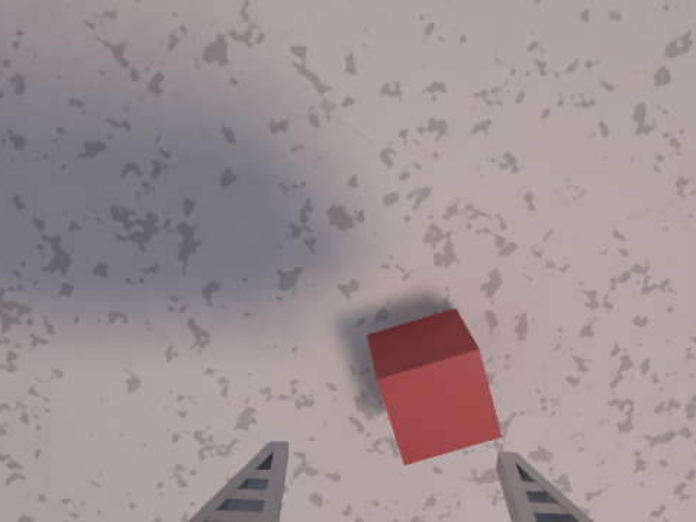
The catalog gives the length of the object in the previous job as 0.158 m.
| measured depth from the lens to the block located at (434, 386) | 0.195 m |
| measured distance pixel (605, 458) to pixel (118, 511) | 0.176 m |
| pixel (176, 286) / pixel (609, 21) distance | 0.153 m |
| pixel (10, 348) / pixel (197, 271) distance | 0.067 m |
